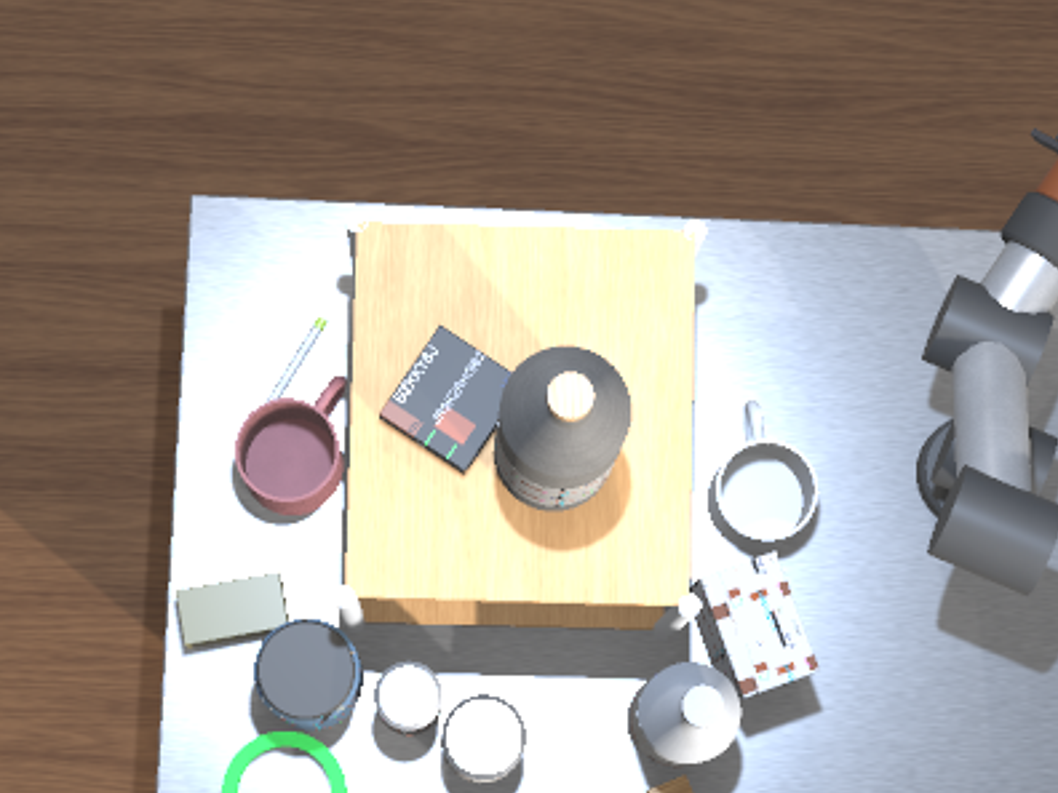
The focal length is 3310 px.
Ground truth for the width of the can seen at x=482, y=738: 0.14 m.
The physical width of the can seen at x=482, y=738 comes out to 0.14 m.
